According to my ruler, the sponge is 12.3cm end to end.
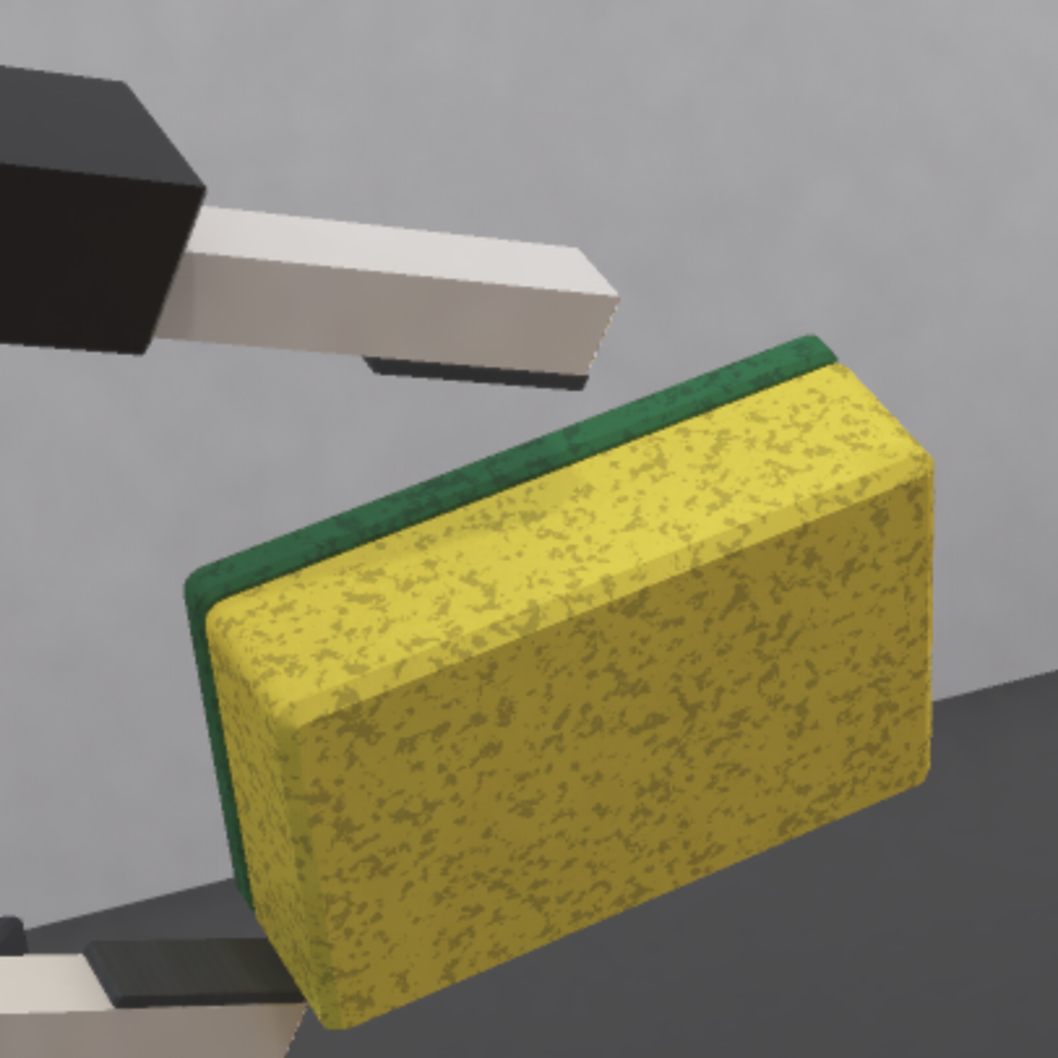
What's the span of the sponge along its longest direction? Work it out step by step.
Actual size = 12.3 cm (your figure)
There's nothing to calculate: the length is 12.3 cm.
